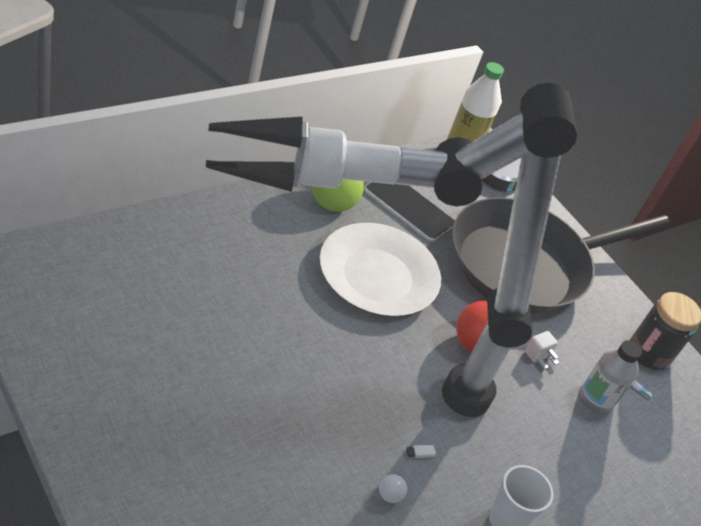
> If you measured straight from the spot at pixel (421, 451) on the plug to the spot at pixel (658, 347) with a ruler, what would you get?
43 centimeters
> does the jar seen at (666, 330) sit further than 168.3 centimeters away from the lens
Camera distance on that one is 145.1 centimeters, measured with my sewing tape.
no
